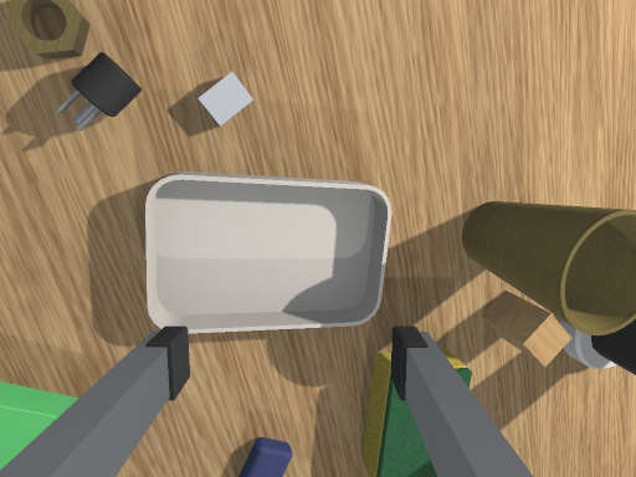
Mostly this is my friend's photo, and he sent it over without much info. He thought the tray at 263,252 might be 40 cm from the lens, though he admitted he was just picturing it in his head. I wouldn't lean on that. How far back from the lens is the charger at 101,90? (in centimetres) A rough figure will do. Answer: ~21 cm
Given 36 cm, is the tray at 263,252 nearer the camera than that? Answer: yep
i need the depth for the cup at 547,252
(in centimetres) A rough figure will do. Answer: ~24 cm
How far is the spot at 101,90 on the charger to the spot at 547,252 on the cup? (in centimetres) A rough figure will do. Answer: ~27 cm
